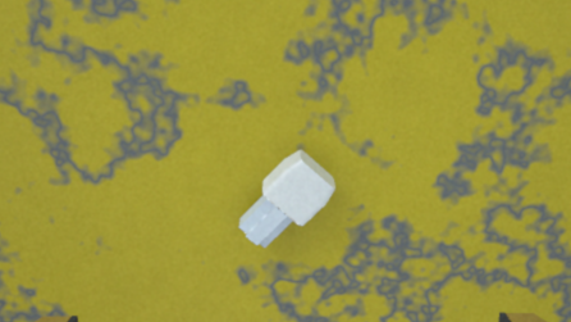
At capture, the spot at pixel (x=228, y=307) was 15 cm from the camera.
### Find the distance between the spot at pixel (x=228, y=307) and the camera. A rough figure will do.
15 cm

